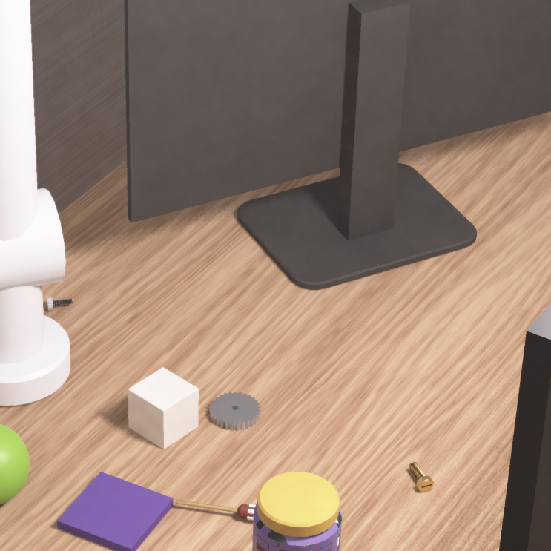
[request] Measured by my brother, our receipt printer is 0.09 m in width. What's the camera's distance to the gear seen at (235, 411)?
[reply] 1.97 m
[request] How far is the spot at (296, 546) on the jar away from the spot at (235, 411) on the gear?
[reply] 0.29 m
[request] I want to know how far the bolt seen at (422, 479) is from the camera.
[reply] 1.89 m
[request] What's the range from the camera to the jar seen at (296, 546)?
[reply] 1.7 m
